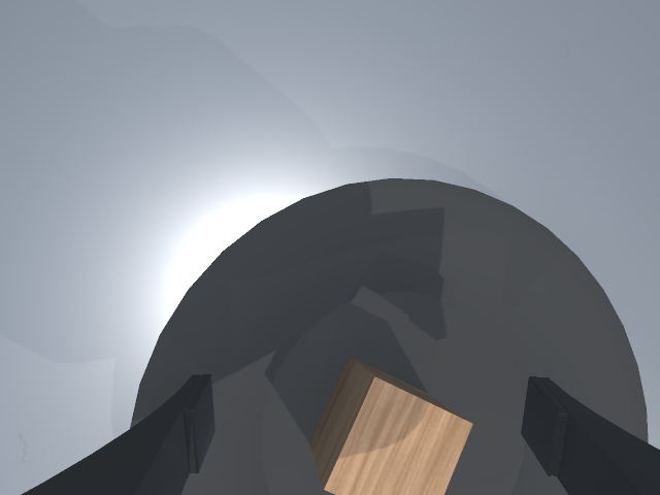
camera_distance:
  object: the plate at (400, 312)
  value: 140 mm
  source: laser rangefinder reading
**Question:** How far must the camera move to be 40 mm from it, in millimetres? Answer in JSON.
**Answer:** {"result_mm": 100}

